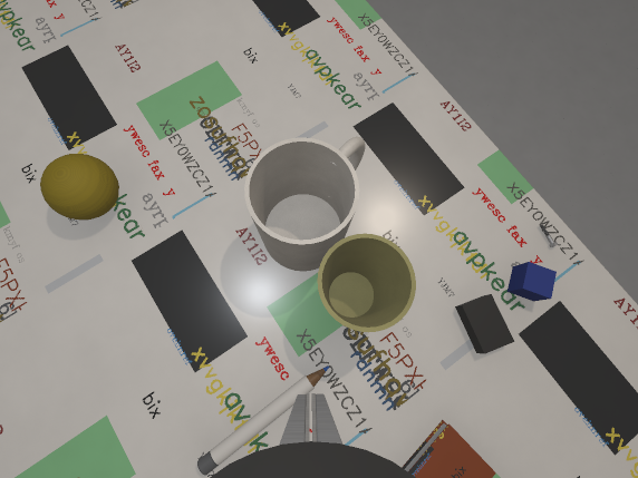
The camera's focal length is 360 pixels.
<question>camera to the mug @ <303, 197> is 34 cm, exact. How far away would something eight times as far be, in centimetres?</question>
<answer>272 cm</answer>
